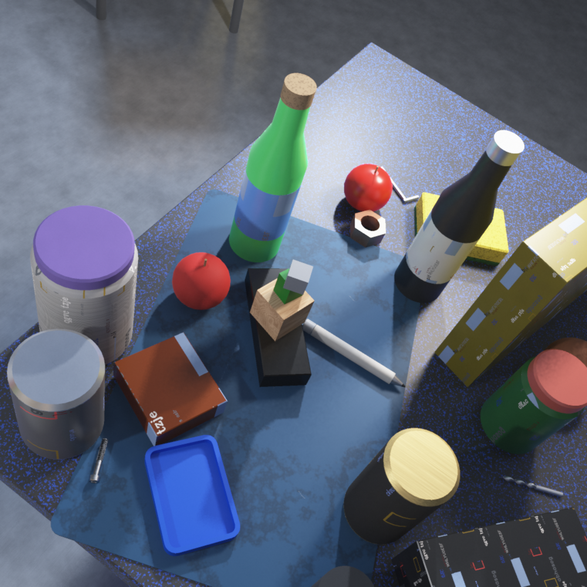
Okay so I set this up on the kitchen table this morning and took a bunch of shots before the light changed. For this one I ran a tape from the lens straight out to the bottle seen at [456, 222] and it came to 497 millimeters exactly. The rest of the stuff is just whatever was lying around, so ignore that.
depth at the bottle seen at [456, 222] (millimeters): 497
